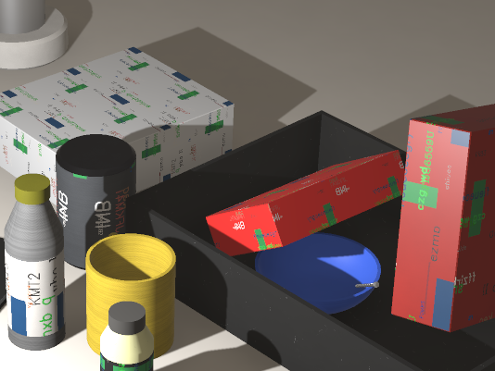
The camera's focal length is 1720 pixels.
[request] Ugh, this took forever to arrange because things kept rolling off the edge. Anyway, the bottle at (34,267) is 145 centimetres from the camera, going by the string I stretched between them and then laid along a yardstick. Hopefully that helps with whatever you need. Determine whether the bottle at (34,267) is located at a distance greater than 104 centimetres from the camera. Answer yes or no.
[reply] Yes
